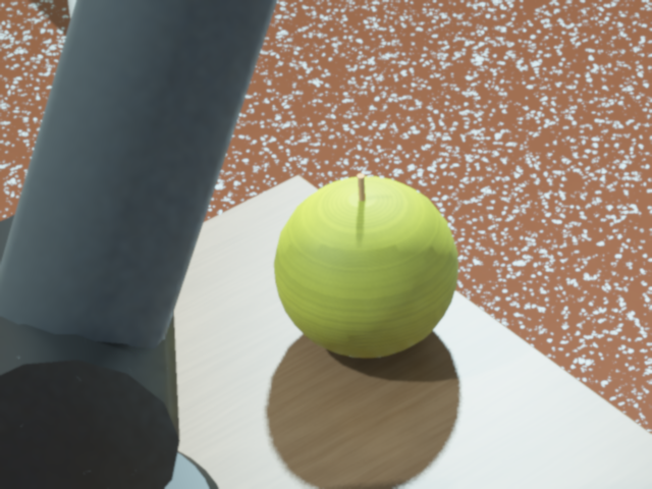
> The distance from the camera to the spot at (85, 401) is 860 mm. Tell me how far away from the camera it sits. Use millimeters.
860 mm
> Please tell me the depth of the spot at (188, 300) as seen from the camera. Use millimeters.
1080 mm
